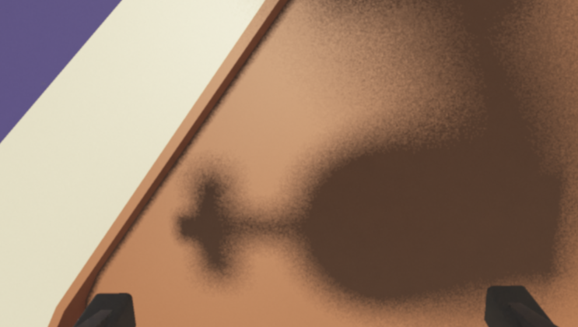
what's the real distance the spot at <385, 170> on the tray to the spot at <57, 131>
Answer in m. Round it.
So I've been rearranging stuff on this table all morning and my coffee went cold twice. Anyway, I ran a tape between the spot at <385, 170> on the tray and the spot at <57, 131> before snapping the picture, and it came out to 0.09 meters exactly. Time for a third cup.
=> Straight line: 0.09 meters.
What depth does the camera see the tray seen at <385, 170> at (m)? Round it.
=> It's 0.13 meters away.
